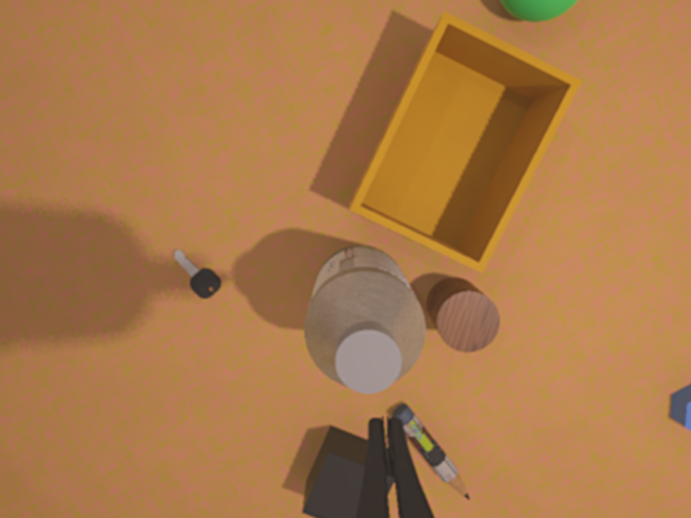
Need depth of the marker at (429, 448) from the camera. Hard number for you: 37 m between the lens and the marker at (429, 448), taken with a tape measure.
That 37 m doesn't fit this picture. I'd estimate 36.9 cm.
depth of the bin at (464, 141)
Estimated at 34.2 cm.
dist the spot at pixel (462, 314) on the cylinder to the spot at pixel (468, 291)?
Approximately 1.6 cm.
